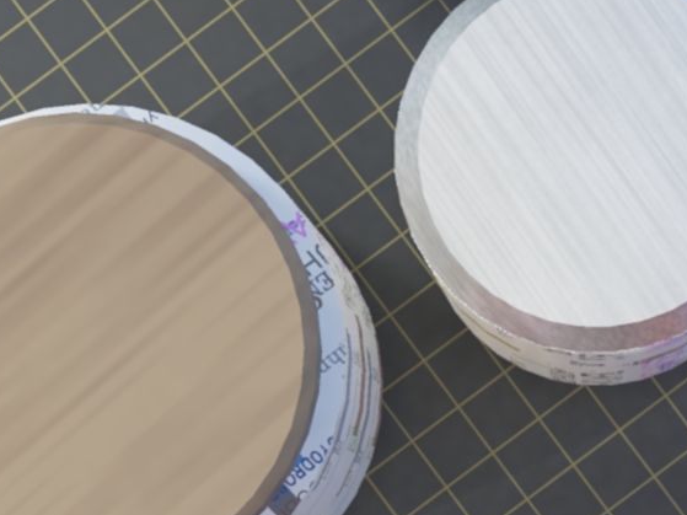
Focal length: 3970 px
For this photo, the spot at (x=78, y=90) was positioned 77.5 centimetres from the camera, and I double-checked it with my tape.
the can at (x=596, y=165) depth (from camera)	64.5 centimetres
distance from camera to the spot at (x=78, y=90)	77.5 centimetres
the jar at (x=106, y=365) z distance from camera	63.3 centimetres
